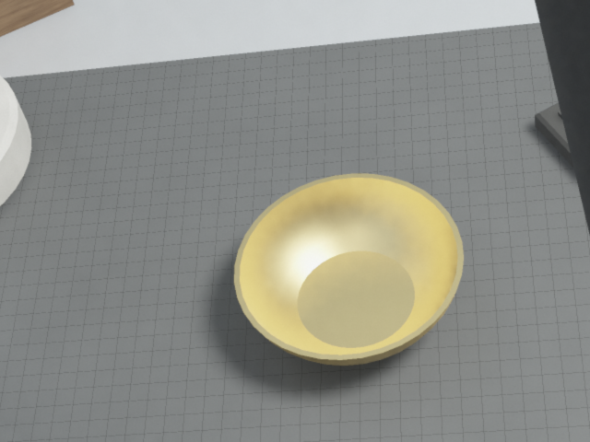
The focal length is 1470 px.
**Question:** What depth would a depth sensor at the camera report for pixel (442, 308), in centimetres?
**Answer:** Approximately 73.8 cm

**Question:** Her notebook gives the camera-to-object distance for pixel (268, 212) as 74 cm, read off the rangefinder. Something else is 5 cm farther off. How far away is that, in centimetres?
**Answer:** 79 cm

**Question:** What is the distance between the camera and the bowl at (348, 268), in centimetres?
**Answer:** Approximately 74.8 cm

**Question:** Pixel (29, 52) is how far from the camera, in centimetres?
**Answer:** Approximately 178.3 cm

